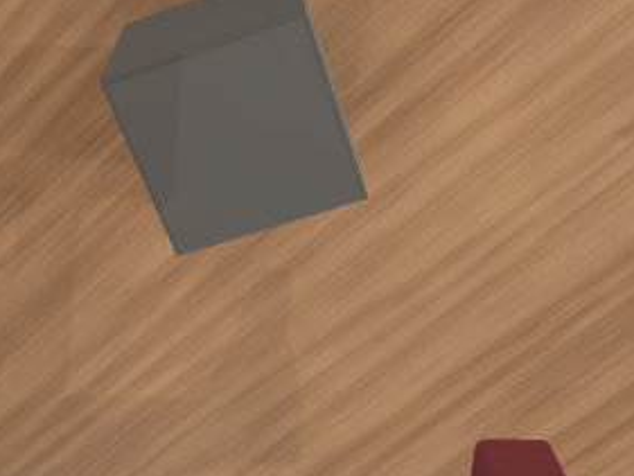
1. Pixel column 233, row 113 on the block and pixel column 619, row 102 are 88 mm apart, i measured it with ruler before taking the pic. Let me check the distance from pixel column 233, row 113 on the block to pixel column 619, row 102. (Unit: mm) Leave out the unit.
88
